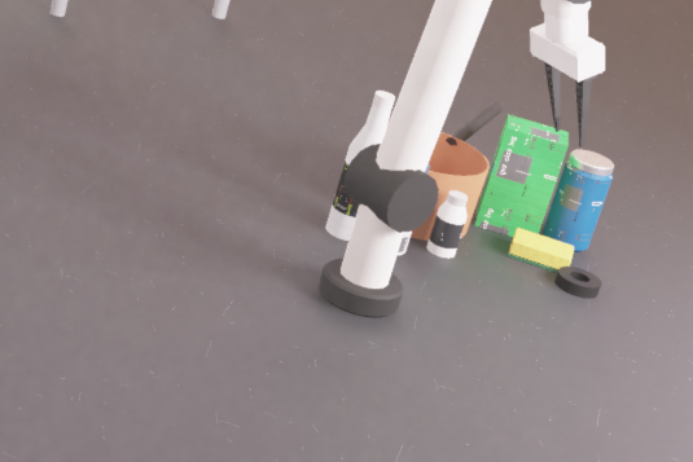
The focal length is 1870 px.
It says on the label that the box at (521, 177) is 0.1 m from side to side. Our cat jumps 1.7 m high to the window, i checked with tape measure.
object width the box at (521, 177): 0.1 m
